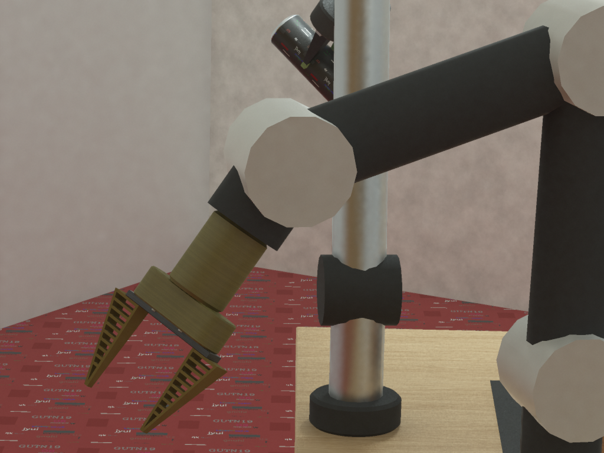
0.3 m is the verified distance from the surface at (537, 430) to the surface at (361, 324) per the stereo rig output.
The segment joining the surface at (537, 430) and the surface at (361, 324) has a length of 0.3 m.
